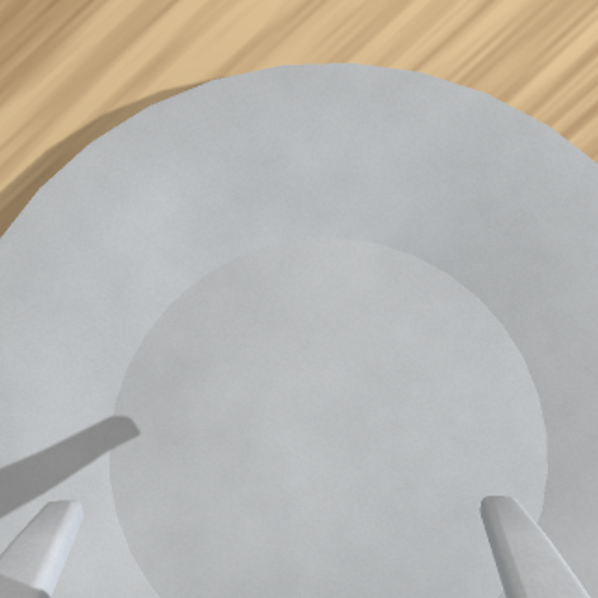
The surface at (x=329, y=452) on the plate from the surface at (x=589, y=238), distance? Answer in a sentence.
Between the surface at (x=329, y=452) on the plate and the surface at (x=589, y=238), the distance is 4 inches.

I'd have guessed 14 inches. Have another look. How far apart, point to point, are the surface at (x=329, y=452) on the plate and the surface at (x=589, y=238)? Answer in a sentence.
Going straight from the surface at (x=329, y=452) on the plate to the surface at (x=589, y=238) covers 4 inches.

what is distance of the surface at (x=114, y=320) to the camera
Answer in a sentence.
The range from the camera to the surface at (x=114, y=320) is 8.8 inches.

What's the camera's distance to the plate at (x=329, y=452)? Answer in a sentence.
The depth of the plate at (x=329, y=452) is 8.6 inches.

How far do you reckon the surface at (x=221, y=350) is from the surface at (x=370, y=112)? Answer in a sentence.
Measured in 3D, the distance from the surface at (x=221, y=350) to the surface at (x=370, y=112) is 3.4 inches.

